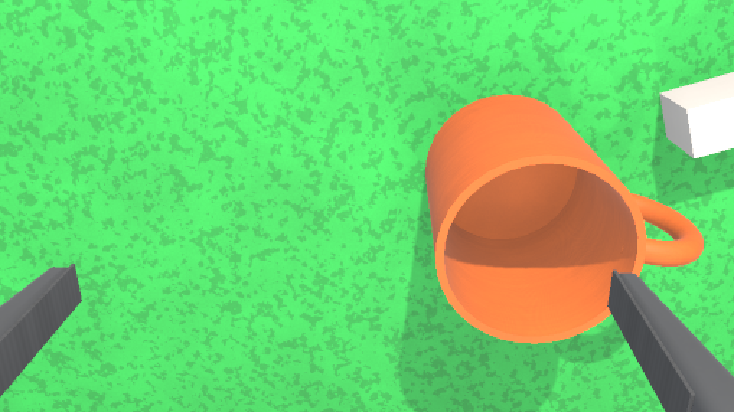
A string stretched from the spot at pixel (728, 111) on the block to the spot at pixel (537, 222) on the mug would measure 9.6 cm.
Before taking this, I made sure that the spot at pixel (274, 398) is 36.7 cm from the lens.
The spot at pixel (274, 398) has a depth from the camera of 36.7 cm.
